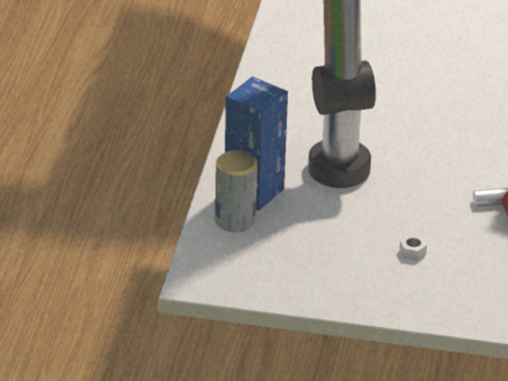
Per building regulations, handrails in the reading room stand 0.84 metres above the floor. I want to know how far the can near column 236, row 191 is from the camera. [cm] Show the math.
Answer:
True size ≈ 6.4 cm
Endpoints: (216, 191), (256, 191)
Apparent size = 256 - 216 = 40 px
Focal length ≈ 2390 px
Depth = focal length × true size / apparent size = 2390 × 6.4 / 40 = 382.4 cm
